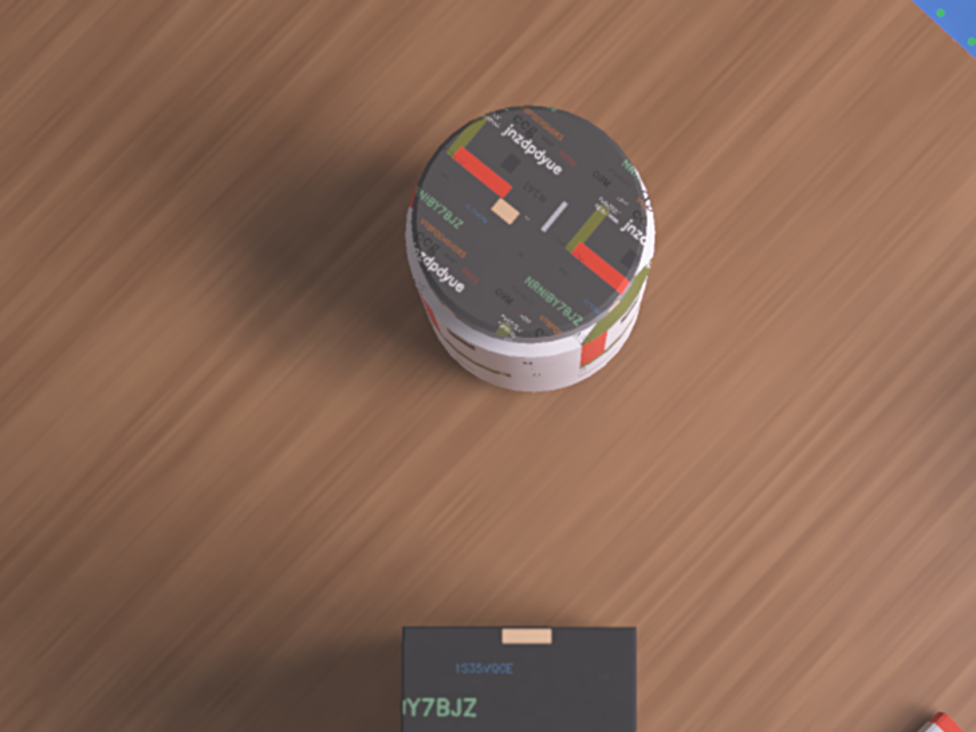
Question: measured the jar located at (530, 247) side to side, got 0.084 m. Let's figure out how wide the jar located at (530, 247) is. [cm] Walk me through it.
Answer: Real span ≈ 8.4 cm (your figure)
There's nothing to calculate: the width is 8.4 cm.
